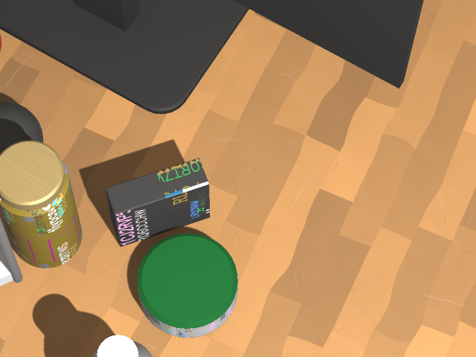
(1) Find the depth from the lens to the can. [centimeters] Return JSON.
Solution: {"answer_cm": 125.8}
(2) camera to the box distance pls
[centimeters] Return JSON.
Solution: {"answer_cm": 124.5}
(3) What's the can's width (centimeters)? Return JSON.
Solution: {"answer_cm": 8.4}
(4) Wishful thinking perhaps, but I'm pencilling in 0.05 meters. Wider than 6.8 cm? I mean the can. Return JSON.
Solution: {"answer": true}
